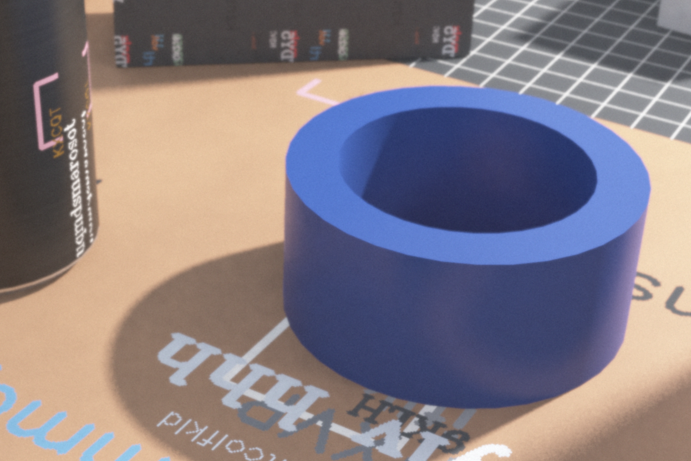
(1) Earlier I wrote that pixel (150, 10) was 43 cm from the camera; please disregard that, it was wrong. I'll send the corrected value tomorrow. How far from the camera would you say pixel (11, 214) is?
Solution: 40.6 cm.
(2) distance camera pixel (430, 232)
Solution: 37.3 cm.
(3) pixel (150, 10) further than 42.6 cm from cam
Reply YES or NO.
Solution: YES.
